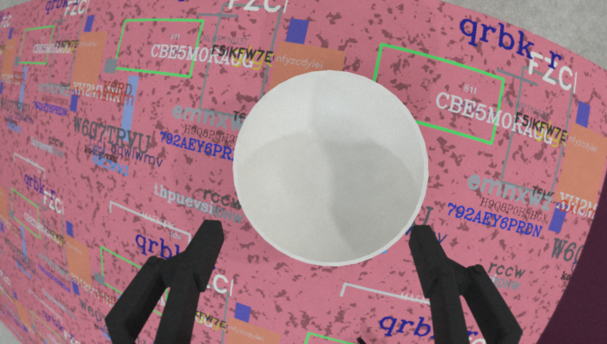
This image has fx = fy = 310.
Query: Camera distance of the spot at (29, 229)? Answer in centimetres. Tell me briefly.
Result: 34.4 cm.
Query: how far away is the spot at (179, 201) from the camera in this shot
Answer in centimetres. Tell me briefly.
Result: Around 26.9 cm.
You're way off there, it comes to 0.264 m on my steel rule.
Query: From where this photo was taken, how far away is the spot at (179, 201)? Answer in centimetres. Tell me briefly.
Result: It's 26.4 cm.
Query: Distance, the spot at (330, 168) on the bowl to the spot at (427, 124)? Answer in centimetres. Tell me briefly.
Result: 8 cm
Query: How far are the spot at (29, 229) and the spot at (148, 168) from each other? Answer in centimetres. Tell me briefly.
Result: I get 30.3 cm.
